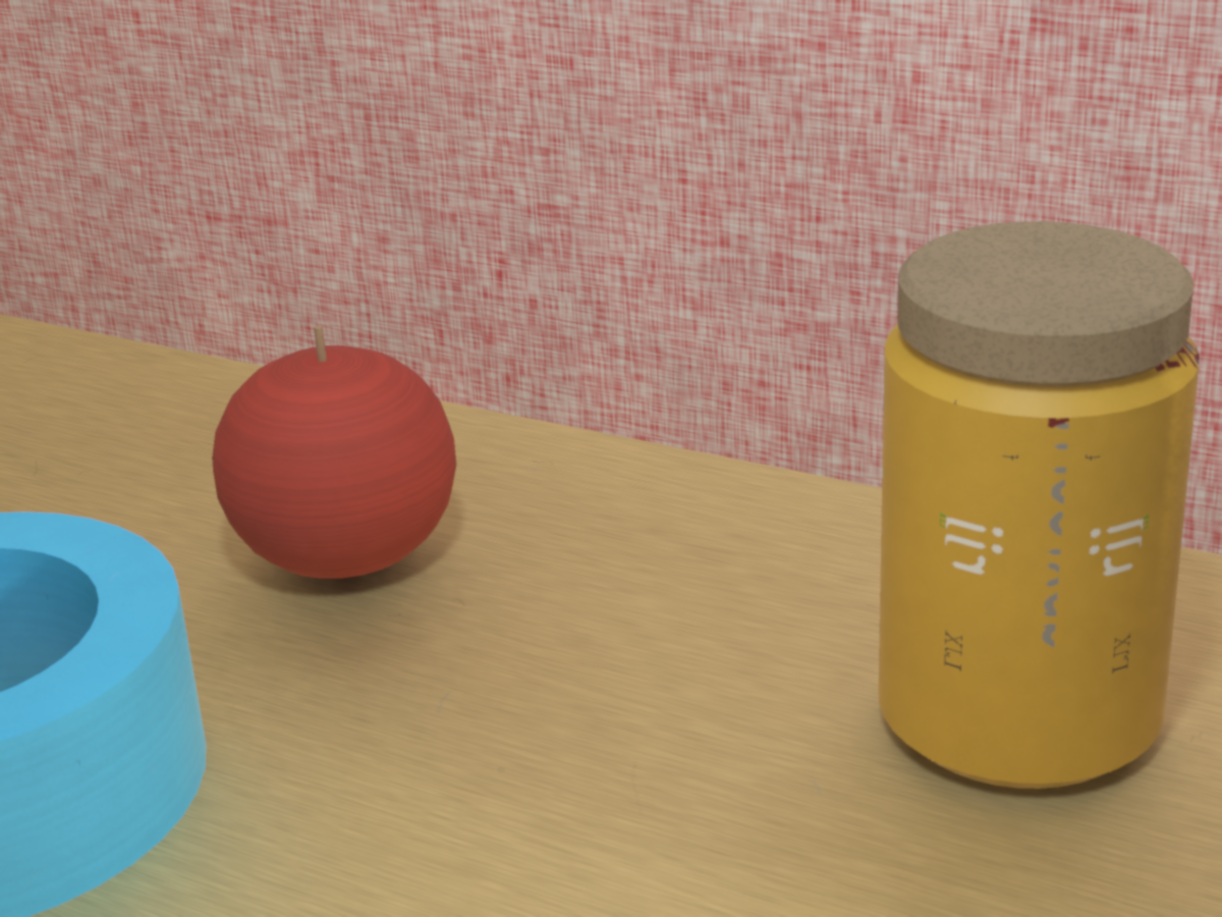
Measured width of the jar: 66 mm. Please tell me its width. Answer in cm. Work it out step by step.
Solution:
Real span = 6.6 cm (from the question)
No estimate is needed, so the answer is 6.6 cm.
